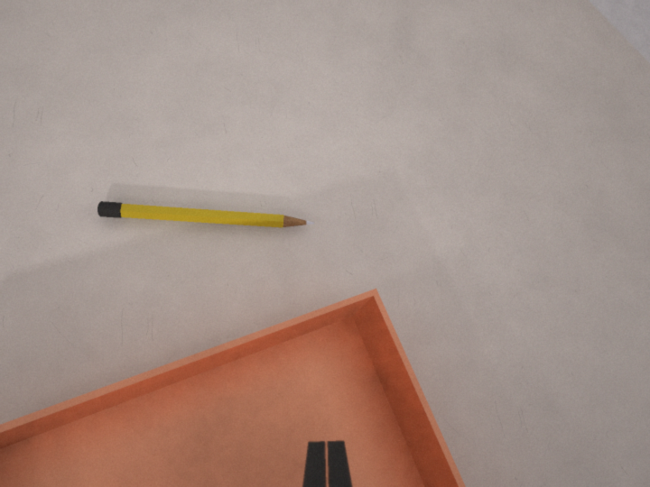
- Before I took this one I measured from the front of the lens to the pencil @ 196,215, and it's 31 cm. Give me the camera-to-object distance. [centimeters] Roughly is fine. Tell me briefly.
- That's given as 31 cm.
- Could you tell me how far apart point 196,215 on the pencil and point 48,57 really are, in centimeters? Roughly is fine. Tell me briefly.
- Straight line: 18 cm.
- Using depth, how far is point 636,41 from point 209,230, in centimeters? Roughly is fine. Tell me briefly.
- It comes to 232 cm.
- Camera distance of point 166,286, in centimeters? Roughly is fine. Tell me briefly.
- 30 cm from the camera.
